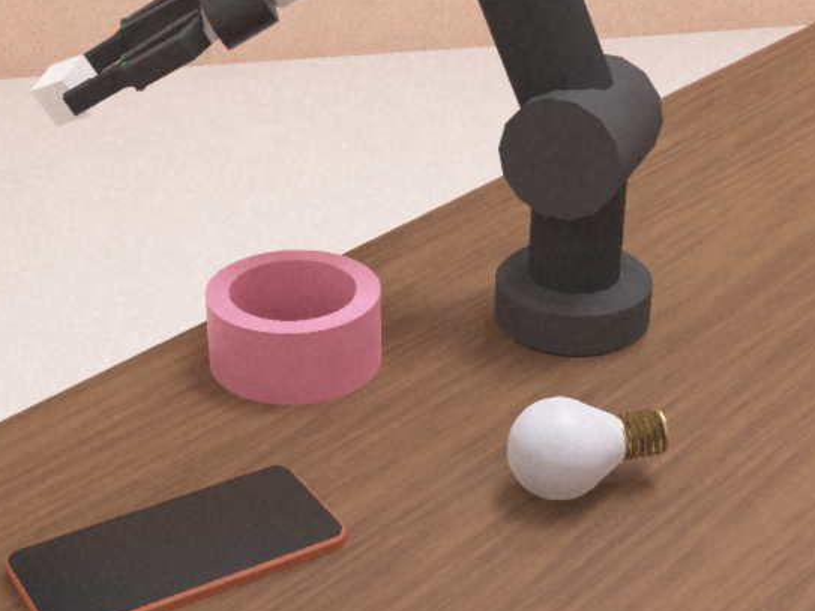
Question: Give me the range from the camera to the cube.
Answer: 107.8 cm.

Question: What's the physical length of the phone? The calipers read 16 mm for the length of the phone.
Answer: About 15.9 cm, going by the photo. Is 16 mm a typo?

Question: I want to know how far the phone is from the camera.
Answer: 79.9 cm.

